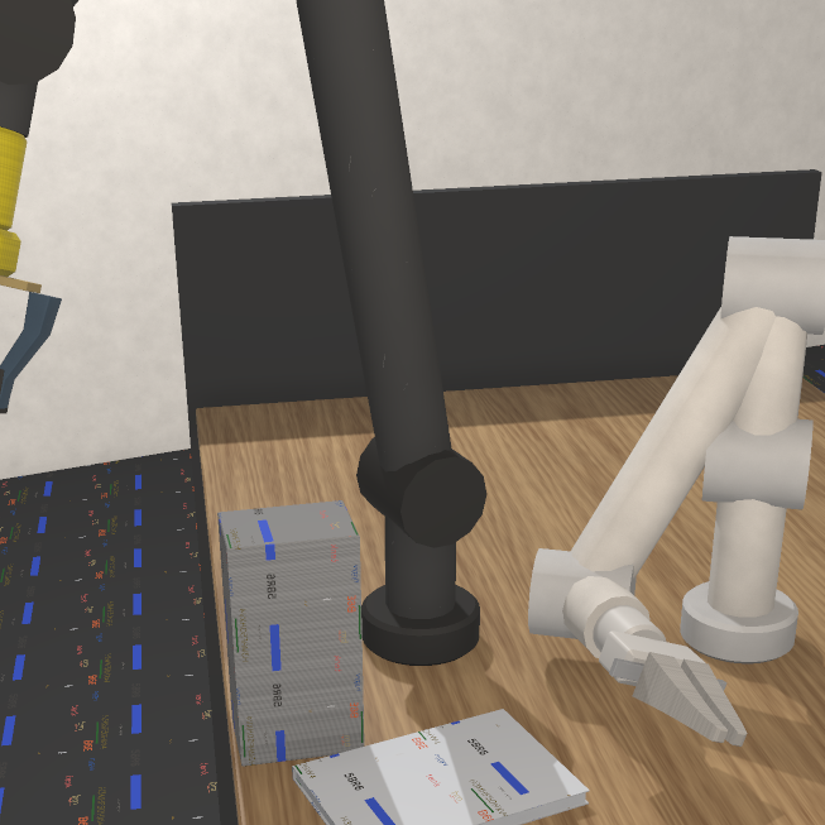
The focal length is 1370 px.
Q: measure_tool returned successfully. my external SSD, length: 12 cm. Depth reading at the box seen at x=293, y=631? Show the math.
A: True size ≈ 19.0 cm
Edge pixels: (287, 505), (305, 758)
Size in pixels = √((305 - 287)² + (758 - 505)²) = 254 px
Distance from the camera = focal length · true size / size in pixels = 1370 · 19.0 / 254 = 102.5 cm
